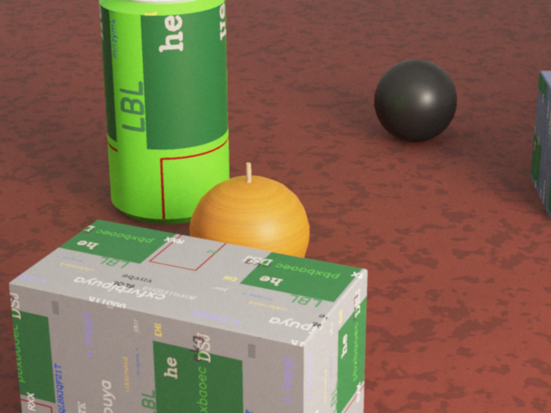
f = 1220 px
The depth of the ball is 80.9 cm.
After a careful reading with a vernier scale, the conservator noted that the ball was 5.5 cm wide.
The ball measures 5.5 cm across.
